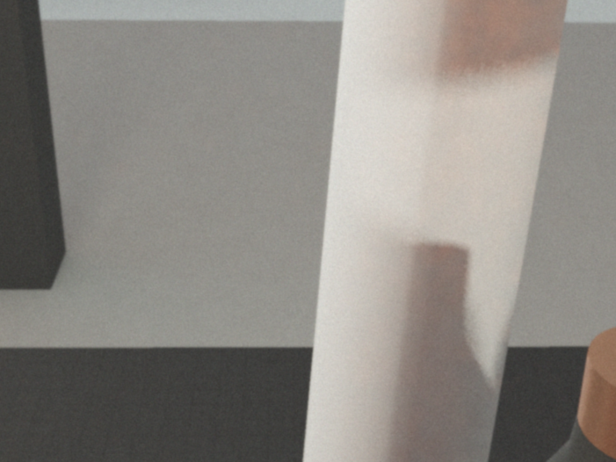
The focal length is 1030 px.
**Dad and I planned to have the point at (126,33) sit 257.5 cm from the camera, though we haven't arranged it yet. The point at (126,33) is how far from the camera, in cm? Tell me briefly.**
443.2 cm from the camera.

